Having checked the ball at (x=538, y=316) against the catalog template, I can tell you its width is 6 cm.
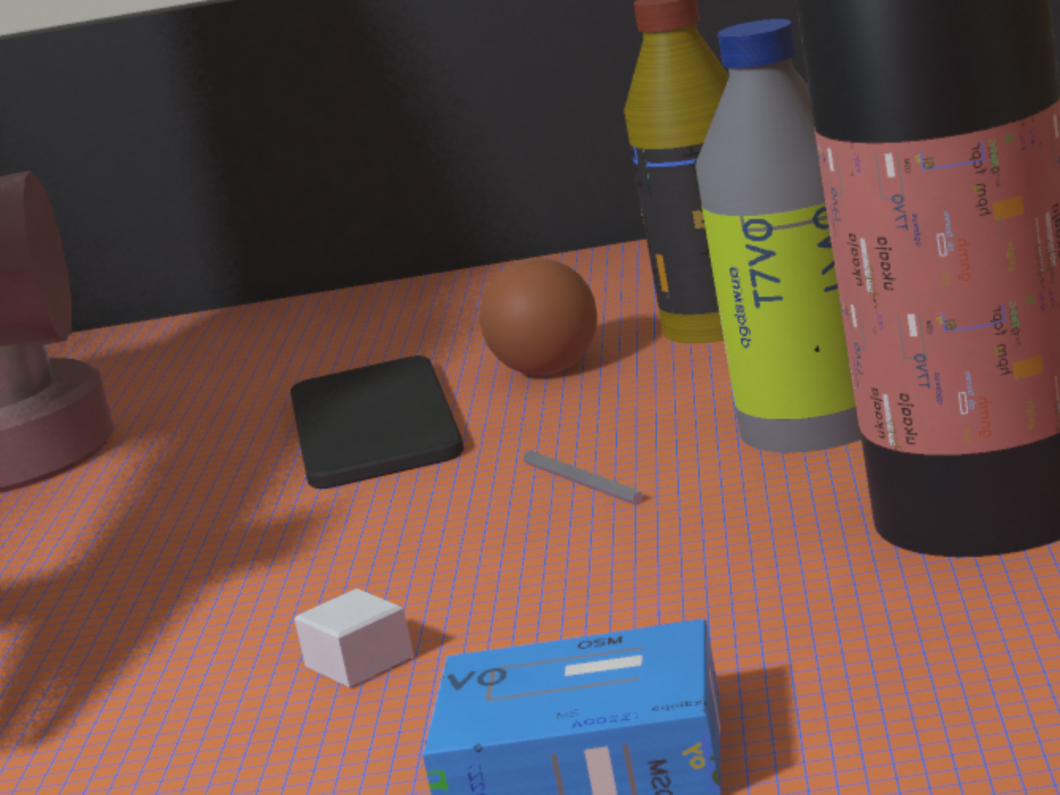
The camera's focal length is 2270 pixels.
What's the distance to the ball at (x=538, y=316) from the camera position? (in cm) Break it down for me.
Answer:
Actual size ≈ 6.0 cm (from the question)
Endpoints: (481, 317), (597, 317)
Apparent size = 597 - 481 = 116 px
Distance = focal length × actual size / apparent size = 2270 × 6.0 / 116 = 117.4 cm
